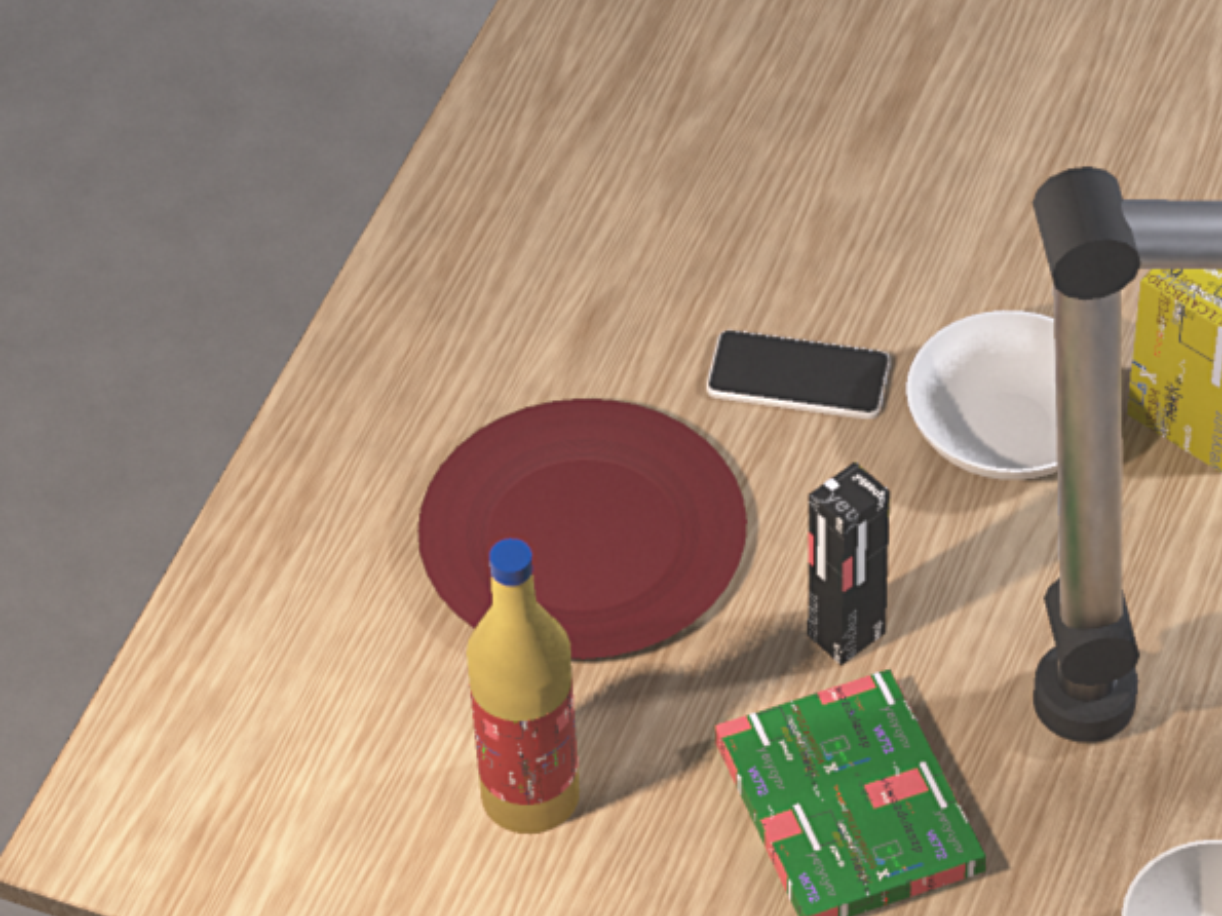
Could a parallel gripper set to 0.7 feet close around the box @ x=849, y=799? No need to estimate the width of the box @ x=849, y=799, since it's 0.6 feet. yes
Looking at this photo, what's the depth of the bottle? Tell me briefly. 12.6 feet.
